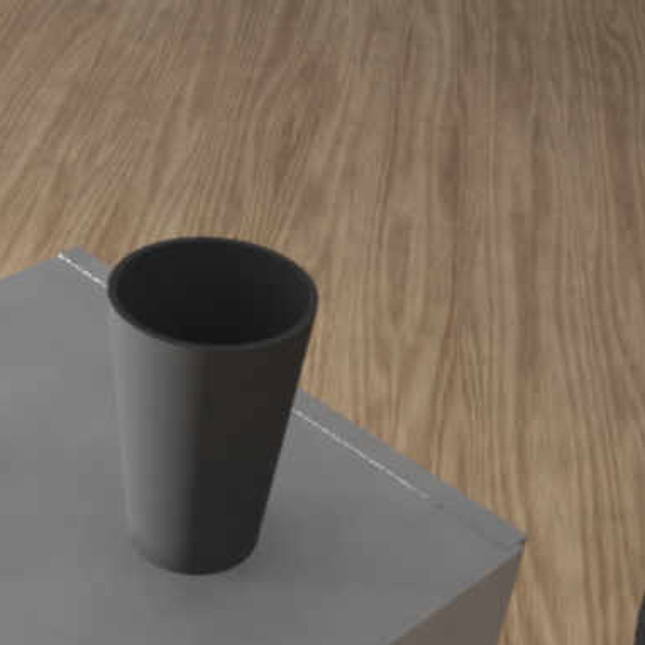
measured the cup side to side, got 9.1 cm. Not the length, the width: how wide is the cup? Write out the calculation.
Physical span = 9.1 cm (your figure)
So the width is 9.1 cm.
